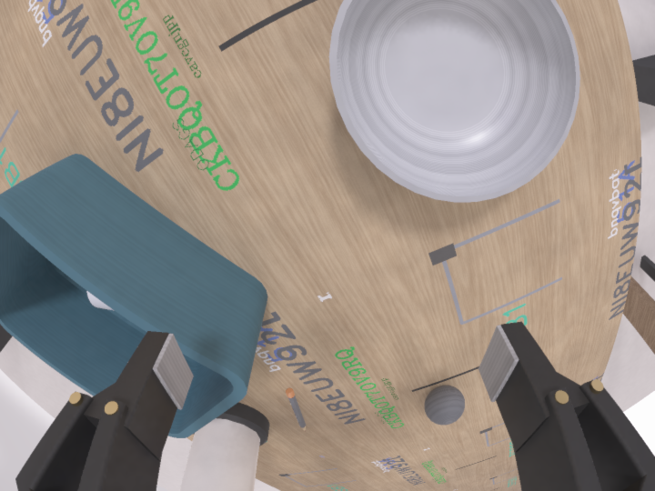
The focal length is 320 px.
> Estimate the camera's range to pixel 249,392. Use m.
0.285 meters
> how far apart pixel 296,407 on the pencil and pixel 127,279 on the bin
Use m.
0.217 meters
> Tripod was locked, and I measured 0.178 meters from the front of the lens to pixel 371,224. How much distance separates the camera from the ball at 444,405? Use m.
0.232 meters
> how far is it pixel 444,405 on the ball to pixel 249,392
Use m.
0.172 meters
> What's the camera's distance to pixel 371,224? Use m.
0.178 meters
